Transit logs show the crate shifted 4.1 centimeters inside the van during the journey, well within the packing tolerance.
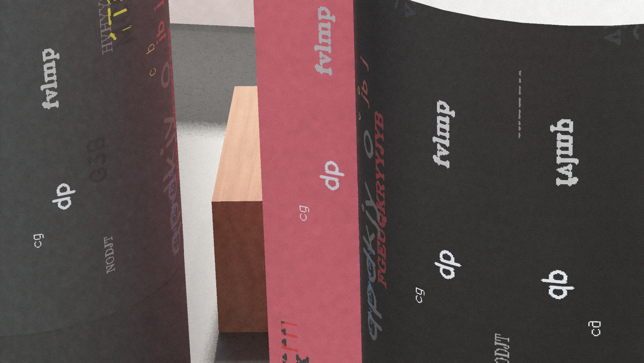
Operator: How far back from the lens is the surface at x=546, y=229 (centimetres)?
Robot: 37.6
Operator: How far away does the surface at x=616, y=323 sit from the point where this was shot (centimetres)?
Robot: 38.3
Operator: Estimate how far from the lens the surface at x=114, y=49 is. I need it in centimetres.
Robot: 49.2
